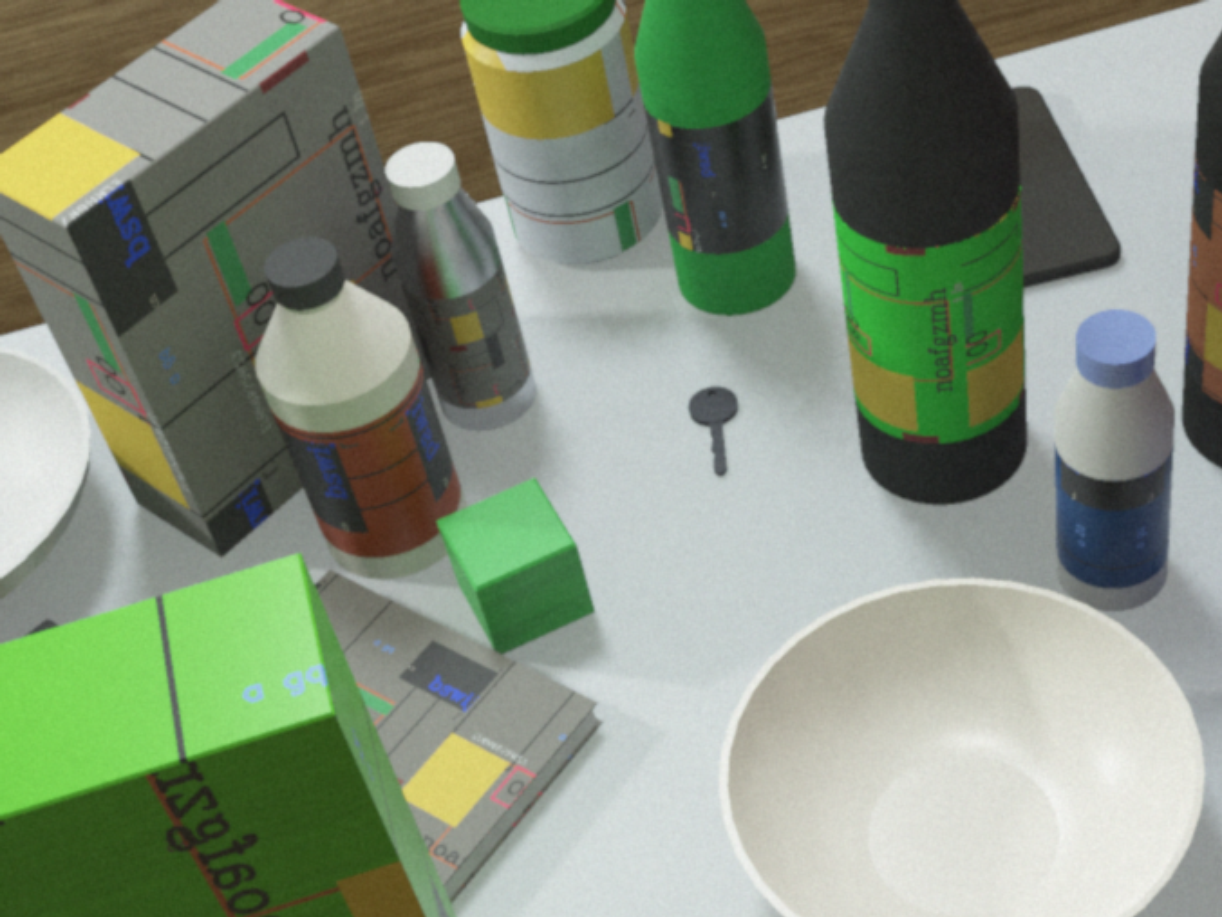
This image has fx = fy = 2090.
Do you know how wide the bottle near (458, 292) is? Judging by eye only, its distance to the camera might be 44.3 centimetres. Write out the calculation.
Distance ~ 94.1 cm
Opposite edges: (408, 299), (505, 272)
Size in pixels = sqrt((505 - 408)**2 + (299 - 272)**2) = 101 px
Physical size = distance * size in pixels / focal length = 94.1 * 101 / 2090 = 4.5 cm
